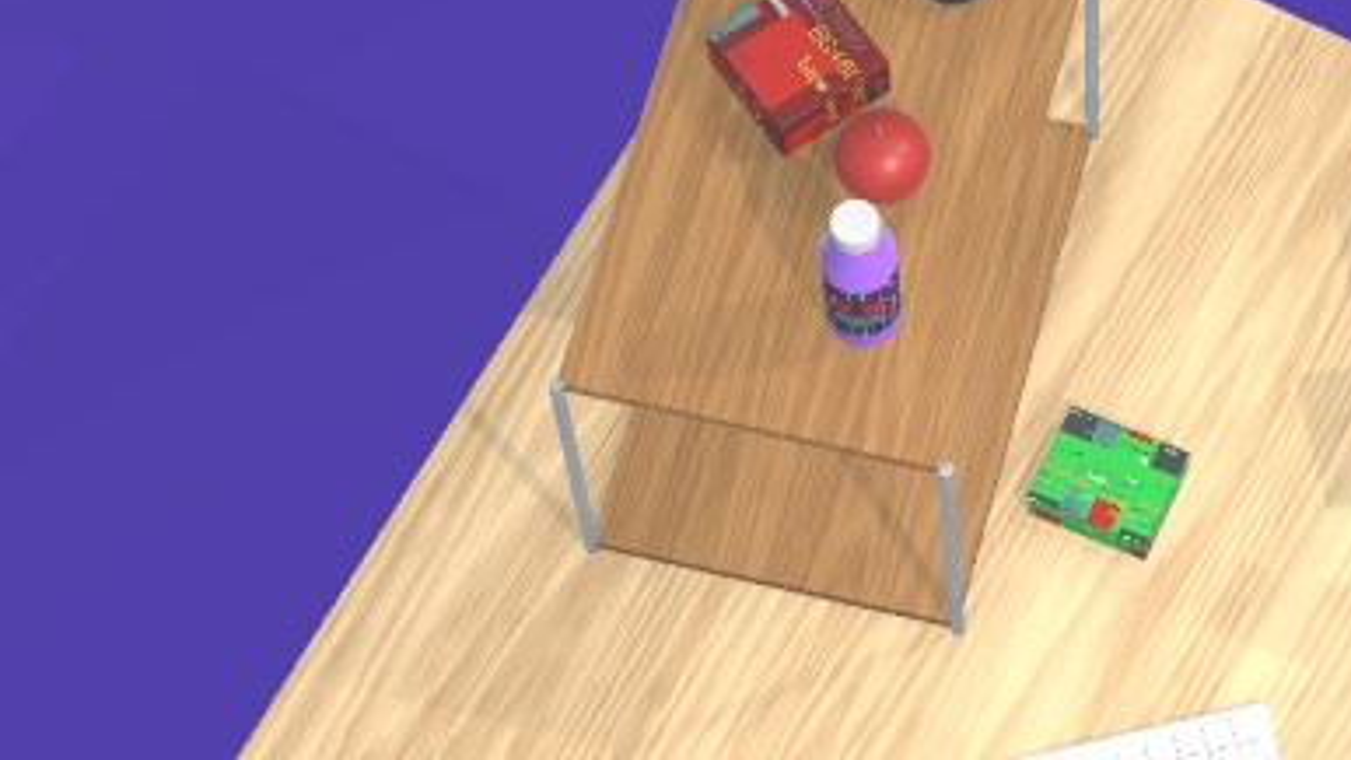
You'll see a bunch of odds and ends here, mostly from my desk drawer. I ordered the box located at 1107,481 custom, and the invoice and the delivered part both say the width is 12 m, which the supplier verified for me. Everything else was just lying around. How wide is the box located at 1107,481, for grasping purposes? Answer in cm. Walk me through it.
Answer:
12 m can't be right, so I'll go by the picture.
Distance ≈ 346.4 cm
Edges: (1047, 458), (1167, 507)
Size in the image = √((1167 − 1047)² + (507 − 458)²) = 130 px
Focal length ≈ 5240 px
Actual size = distance × size in the image / focal length = 346.4 × 130 / 5240 = 8.6 cm
